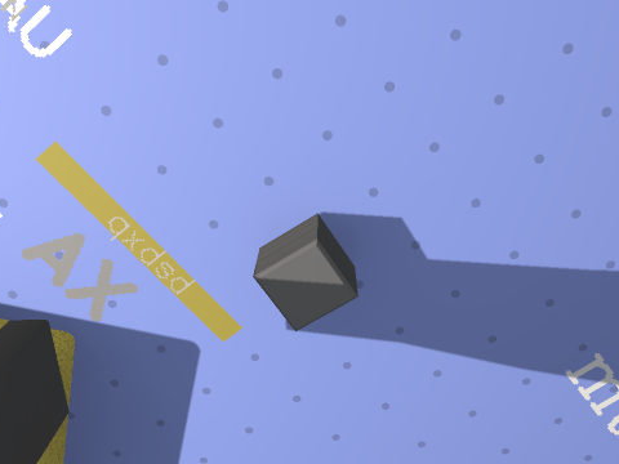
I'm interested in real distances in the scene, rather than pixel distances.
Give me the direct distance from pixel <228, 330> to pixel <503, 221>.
Approx. 73 mm.

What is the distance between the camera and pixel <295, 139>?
Approx. 131 mm.

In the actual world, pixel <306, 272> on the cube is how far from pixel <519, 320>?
Approx. 60 mm.

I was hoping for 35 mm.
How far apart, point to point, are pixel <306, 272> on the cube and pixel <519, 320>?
Approx. 60 mm.

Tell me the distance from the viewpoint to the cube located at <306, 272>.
Approx. 126 mm.

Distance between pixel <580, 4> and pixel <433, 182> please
Approx. 47 mm.

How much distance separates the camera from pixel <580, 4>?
Approx. 119 mm.

